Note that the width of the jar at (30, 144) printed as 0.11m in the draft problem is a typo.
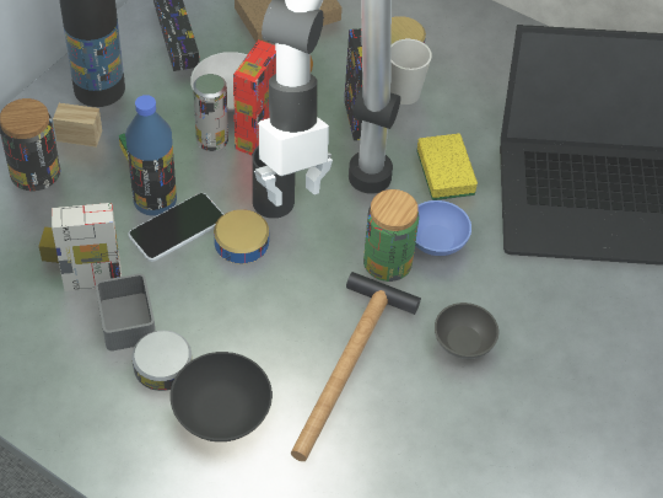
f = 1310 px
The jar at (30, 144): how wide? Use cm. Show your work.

Depth ≈ 203.4 cm
Opposite edges: (4, 150), (54, 139)
Size in the image = √((54 - 4)² + (150 - 139)²) = 51 px
True size = depth · size in the image / focal length = 203.4 · 51 / 1310 = 7.9 cm
